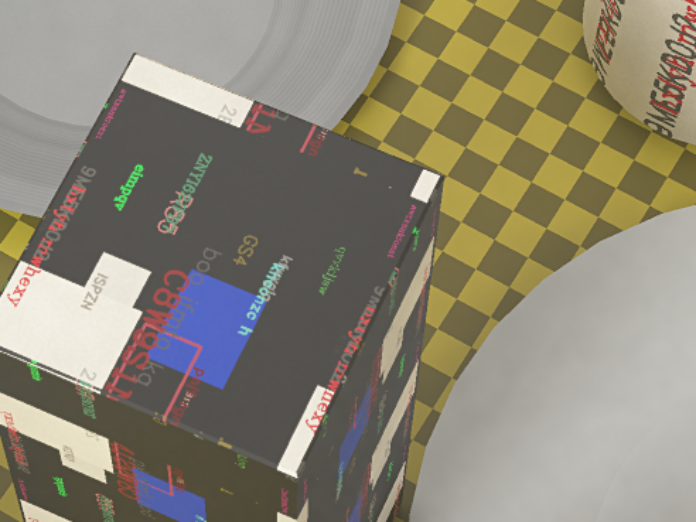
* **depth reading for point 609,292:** 72.9cm
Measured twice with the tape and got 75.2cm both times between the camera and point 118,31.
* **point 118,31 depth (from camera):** 75.2cm
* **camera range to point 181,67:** 74.7cm
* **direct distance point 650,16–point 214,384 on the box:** 24.8cm
